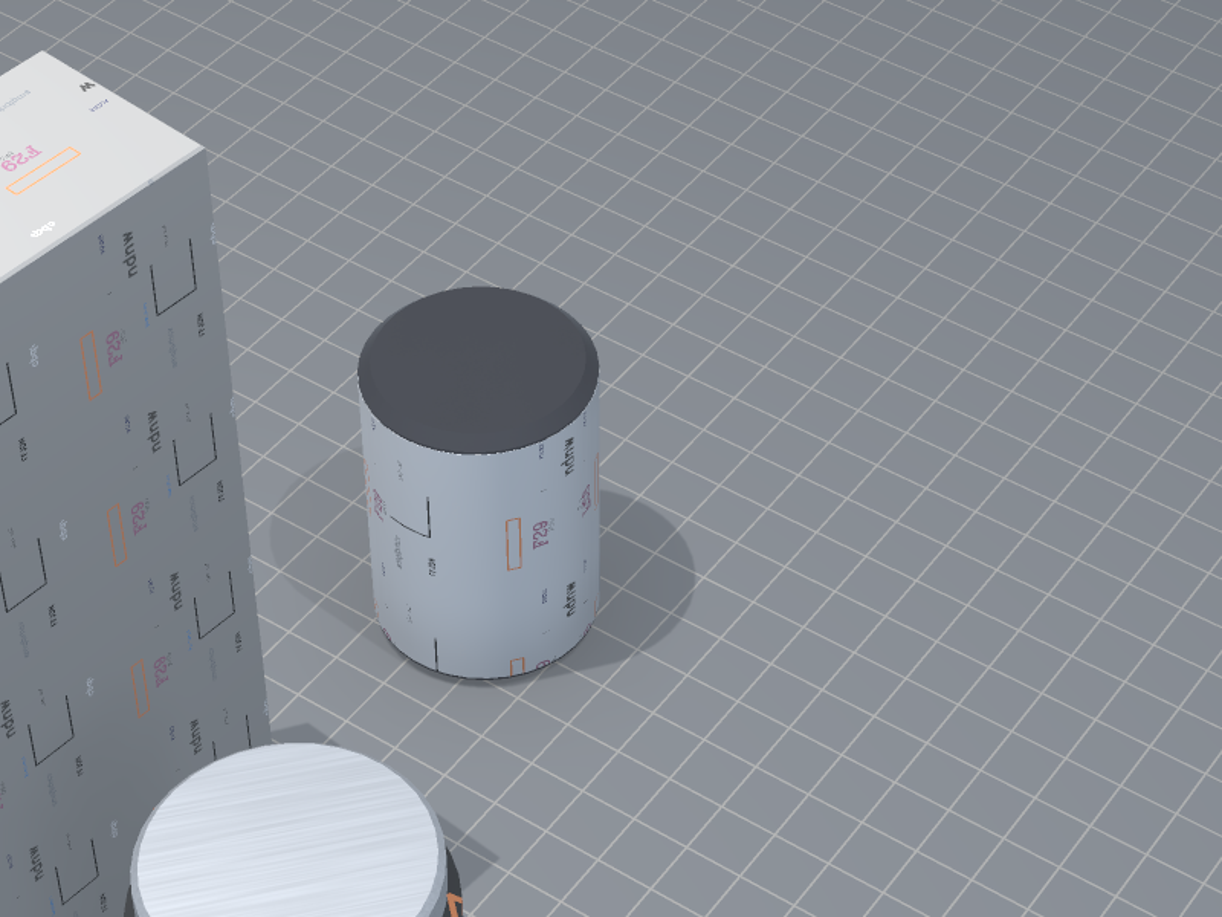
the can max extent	12.6 centimeters.
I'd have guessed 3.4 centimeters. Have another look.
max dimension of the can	12.6 centimeters.
